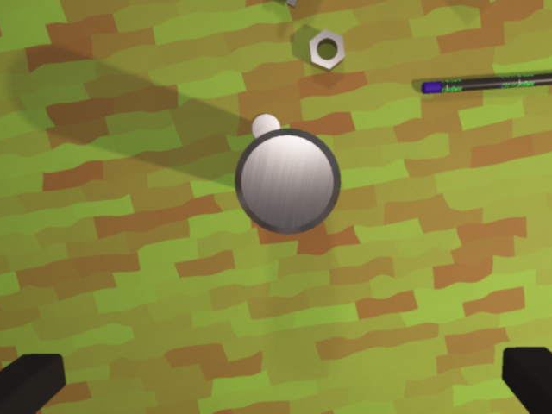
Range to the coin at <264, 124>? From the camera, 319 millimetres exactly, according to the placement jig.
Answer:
The camera is 319 millimetres from the coin at <264, 124>.
